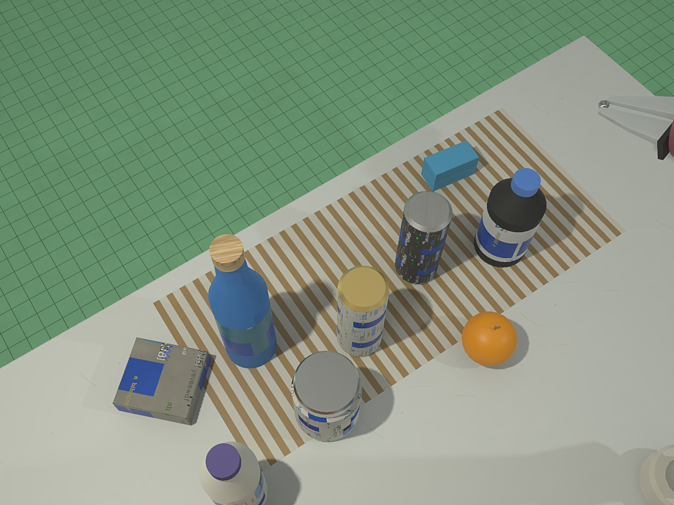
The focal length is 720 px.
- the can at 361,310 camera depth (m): 0.72
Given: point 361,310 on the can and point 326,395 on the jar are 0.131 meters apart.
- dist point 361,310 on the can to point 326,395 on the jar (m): 0.131
